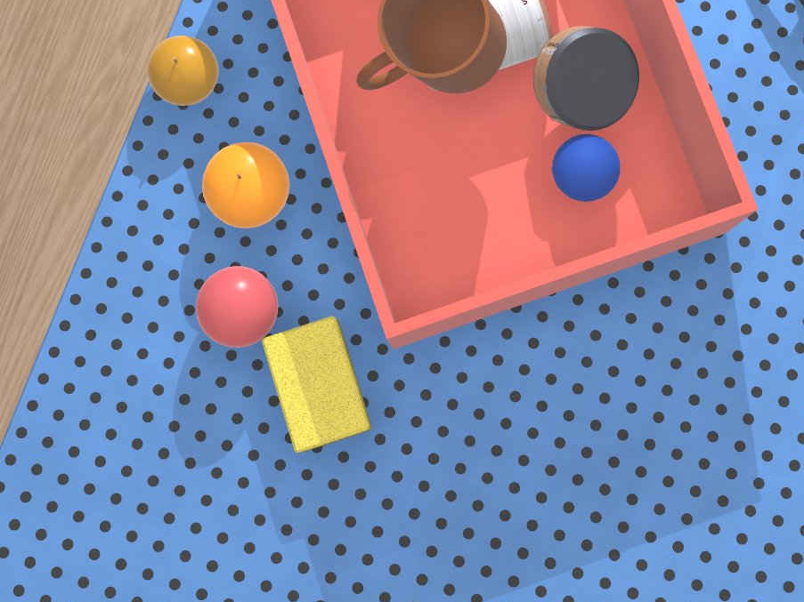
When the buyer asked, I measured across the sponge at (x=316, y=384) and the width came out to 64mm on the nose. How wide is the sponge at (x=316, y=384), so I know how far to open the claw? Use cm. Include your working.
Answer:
Real size ≈ 6.4 cm (your figure)
Answer: 6.4 cm
